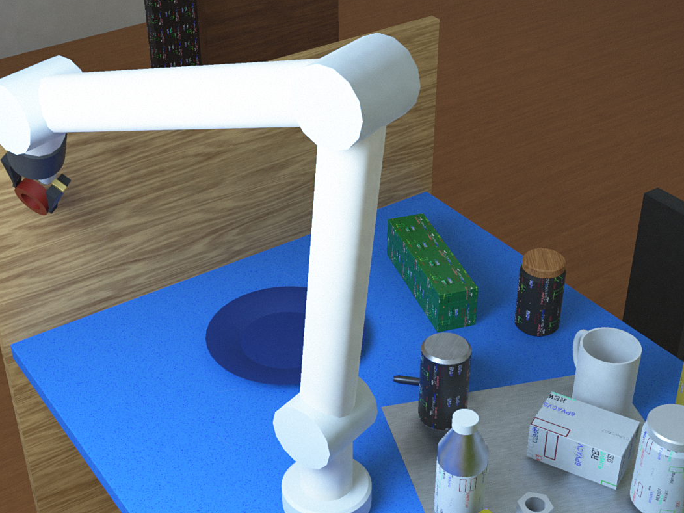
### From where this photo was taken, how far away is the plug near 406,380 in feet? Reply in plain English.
Depth: 5.2 ft.

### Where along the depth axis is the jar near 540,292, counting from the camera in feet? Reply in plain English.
Looks like 5.3 ft.

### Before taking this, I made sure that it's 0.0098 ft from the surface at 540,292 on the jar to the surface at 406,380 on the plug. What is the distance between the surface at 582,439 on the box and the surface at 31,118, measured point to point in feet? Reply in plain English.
I get 2.5 ft.

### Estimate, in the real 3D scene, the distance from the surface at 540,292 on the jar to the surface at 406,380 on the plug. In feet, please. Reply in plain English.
0.0098 ft can't be right. It looks like about 0.8 ft.

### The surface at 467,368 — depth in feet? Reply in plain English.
The depth is 4.7 ft.

